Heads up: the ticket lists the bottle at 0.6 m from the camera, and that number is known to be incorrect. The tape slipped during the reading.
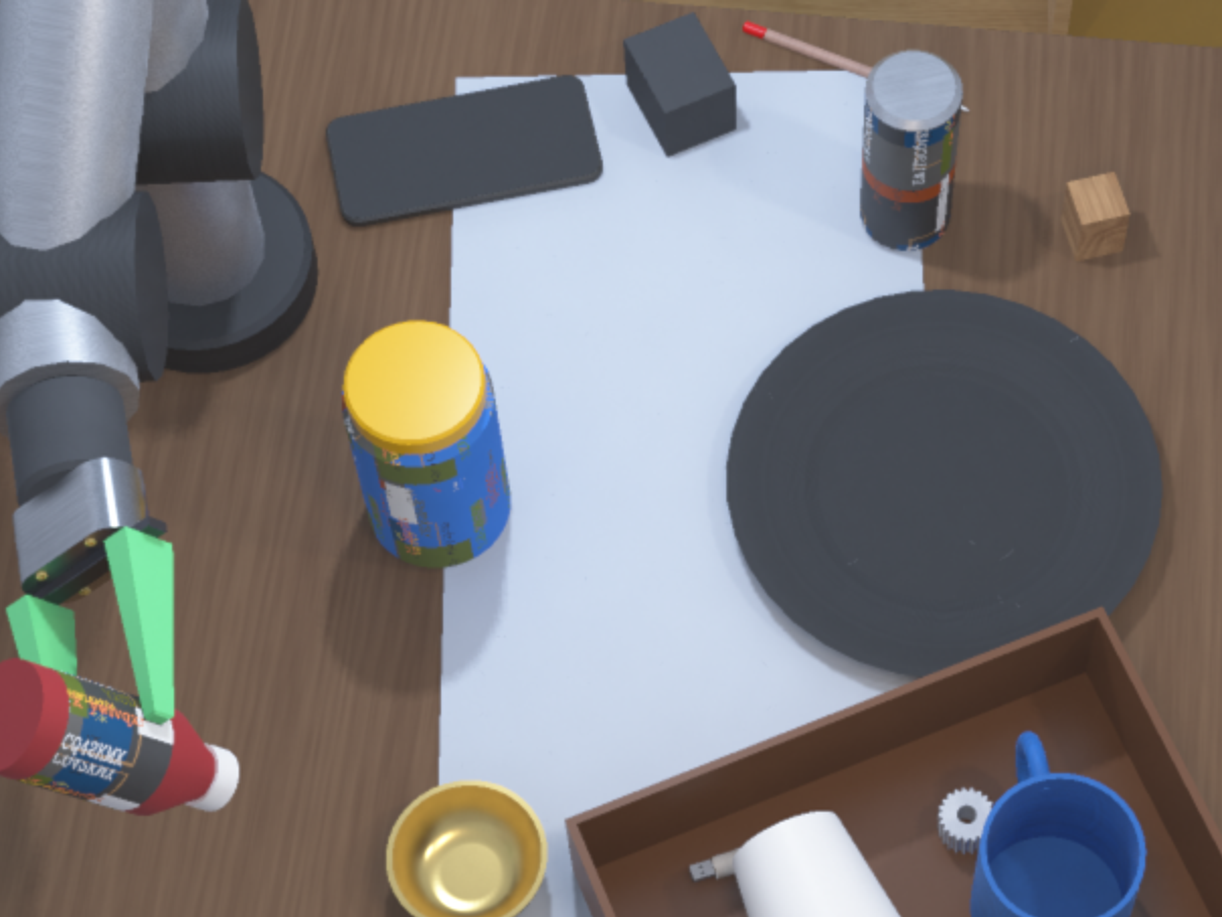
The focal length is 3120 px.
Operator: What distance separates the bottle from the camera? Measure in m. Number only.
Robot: 1.4
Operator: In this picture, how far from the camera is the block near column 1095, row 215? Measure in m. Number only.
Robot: 1.8
